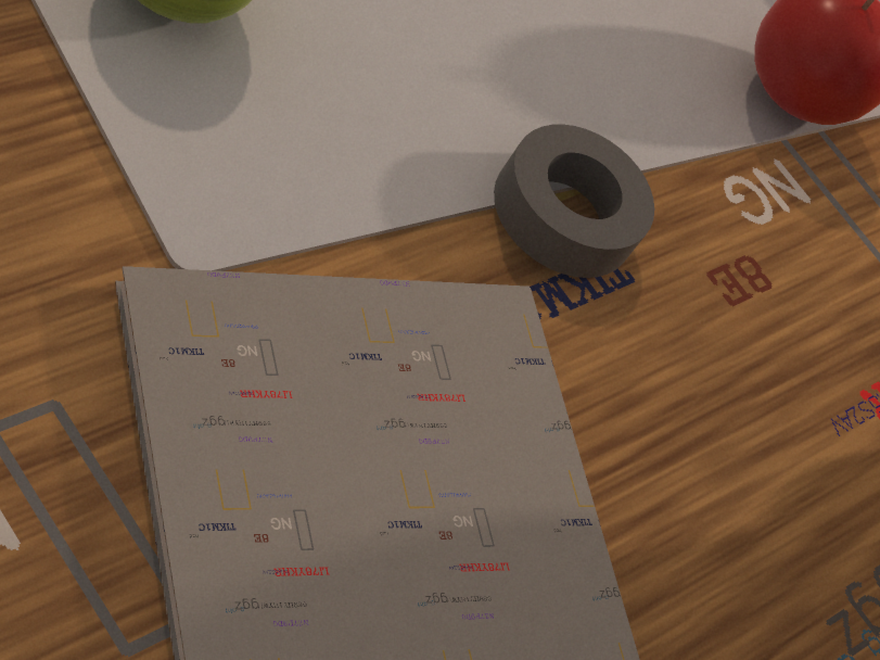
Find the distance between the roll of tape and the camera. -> 732 millimeters
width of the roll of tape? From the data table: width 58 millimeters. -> 58 millimeters
